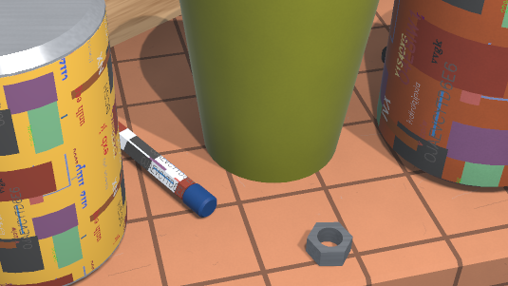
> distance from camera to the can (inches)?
9.6 inches.
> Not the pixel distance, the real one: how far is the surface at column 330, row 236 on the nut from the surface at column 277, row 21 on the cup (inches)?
3.7 inches.
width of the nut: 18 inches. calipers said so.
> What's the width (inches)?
It looks closer to 0.7 inches, so I'd double-check that 18 inches.
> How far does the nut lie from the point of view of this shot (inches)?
12.5 inches.
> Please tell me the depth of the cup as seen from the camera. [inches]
11.1 inches.
